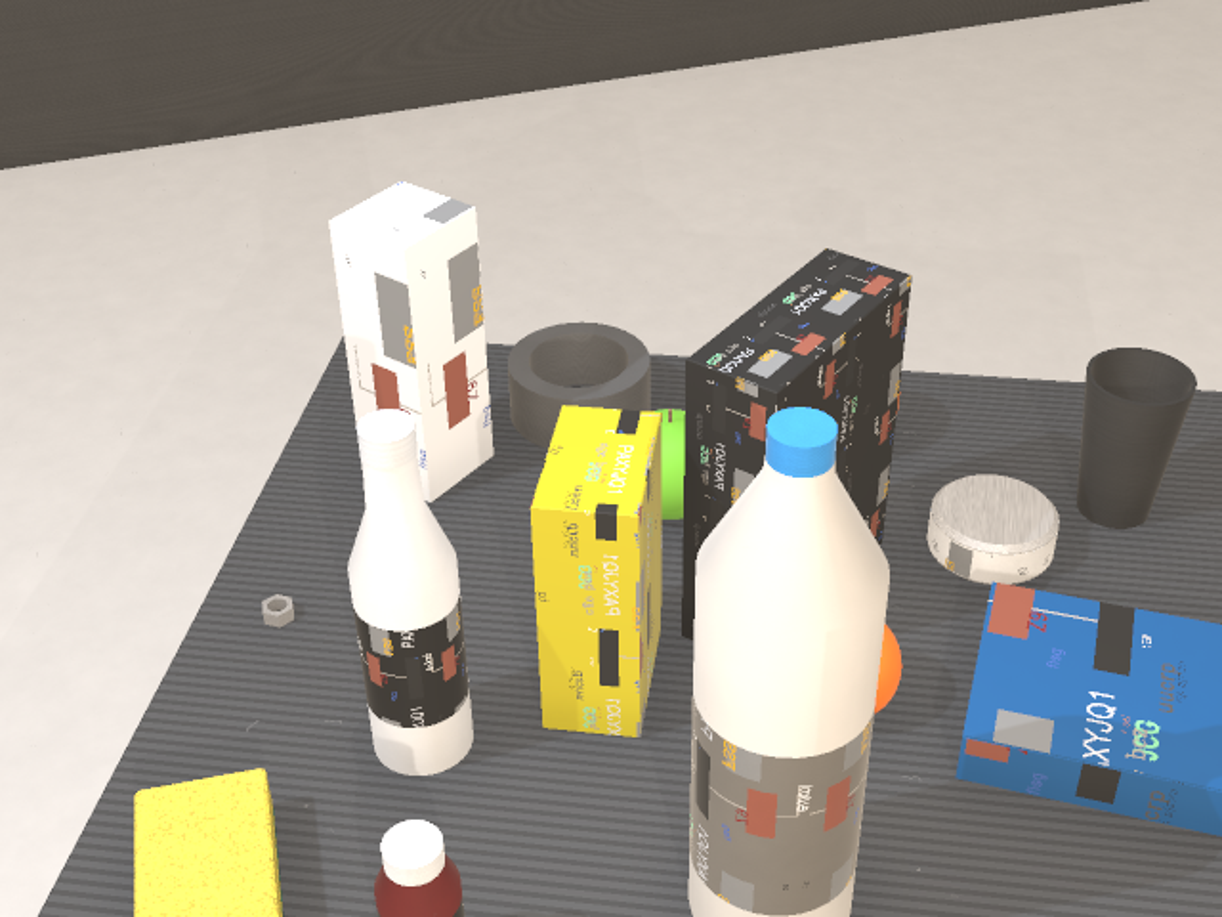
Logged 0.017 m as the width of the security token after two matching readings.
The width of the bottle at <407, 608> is 0.058 m.
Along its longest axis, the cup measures 0.125 m.
